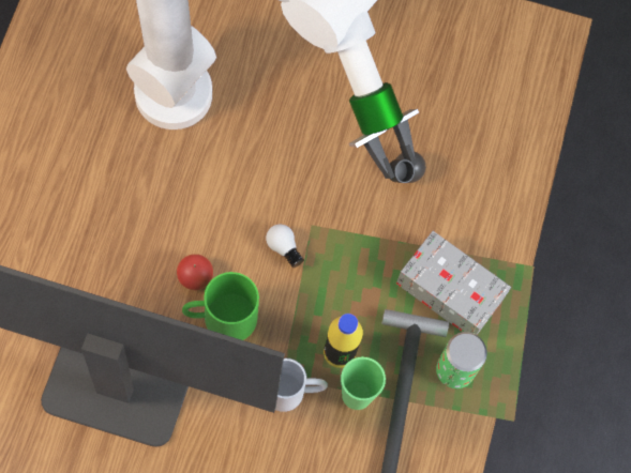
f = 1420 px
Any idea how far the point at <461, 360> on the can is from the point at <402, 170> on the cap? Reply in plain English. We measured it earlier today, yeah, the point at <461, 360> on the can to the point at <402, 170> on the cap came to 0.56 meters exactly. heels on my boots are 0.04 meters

It comes to 0.56 meters.

